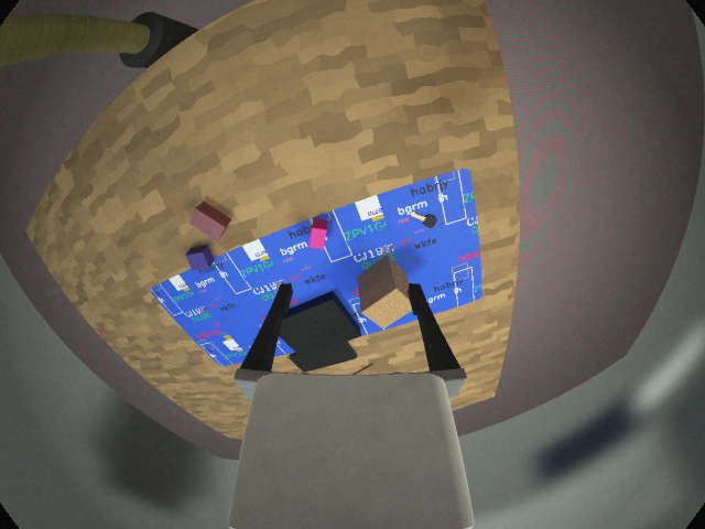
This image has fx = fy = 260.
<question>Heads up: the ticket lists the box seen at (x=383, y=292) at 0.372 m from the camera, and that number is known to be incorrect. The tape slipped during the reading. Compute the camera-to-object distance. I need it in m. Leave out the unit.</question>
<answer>0.374</answer>
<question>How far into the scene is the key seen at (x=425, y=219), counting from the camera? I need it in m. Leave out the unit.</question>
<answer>0.397</answer>
